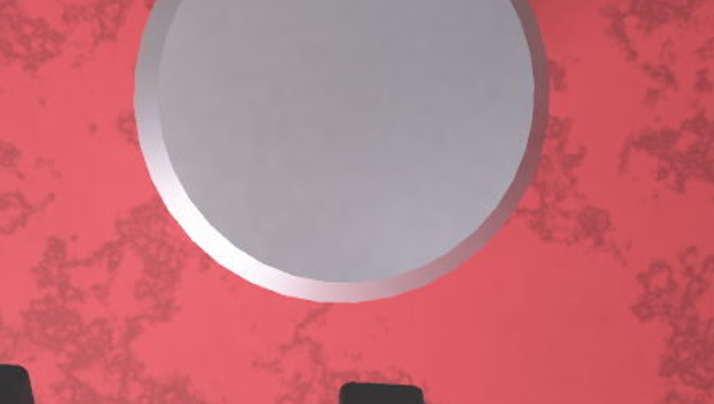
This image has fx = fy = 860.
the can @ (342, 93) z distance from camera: 13.2 centimeters
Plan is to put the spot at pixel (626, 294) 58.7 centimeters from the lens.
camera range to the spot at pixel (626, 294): 27.3 centimeters
